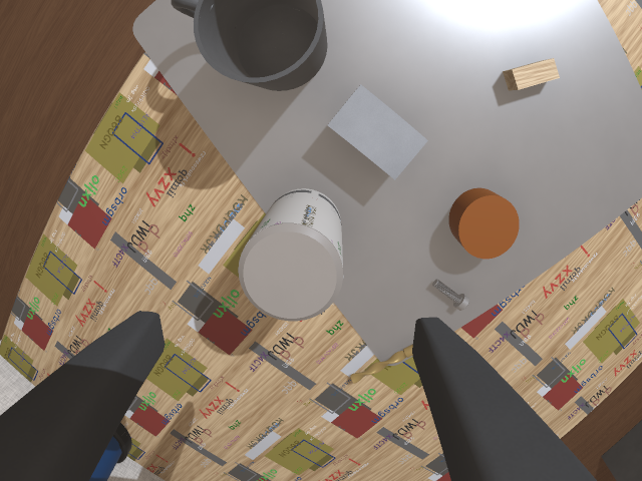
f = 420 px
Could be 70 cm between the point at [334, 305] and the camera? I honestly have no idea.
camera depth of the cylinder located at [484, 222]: 33.1 cm
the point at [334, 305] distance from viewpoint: 39.6 cm
